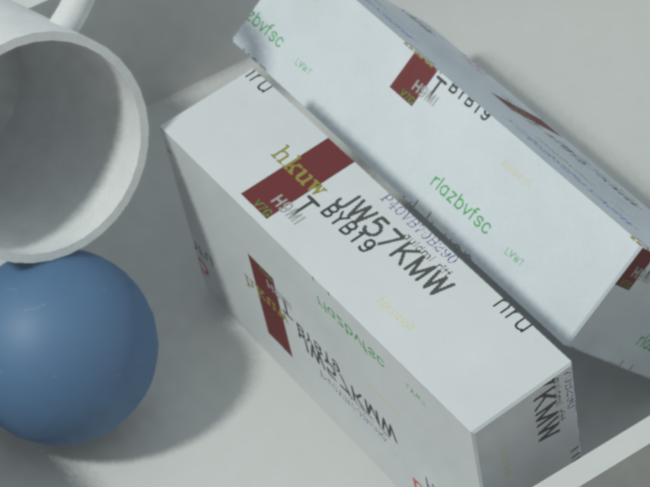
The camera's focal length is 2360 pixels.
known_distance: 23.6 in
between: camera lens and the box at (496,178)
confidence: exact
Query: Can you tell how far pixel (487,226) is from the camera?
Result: 23.5 in.
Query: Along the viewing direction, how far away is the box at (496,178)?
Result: It's 23.6 in.
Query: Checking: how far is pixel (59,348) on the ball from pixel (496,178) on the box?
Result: Straight line: 4.6 in.
